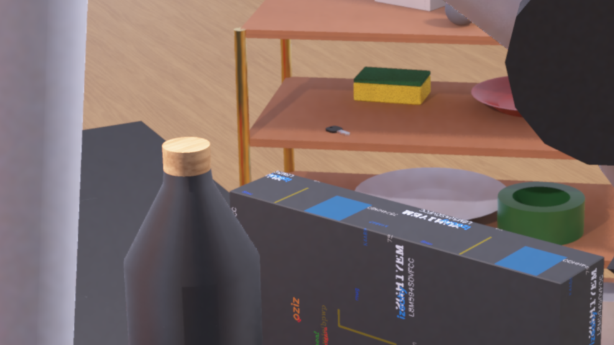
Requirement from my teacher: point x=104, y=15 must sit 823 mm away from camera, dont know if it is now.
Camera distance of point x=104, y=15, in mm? 5104 mm
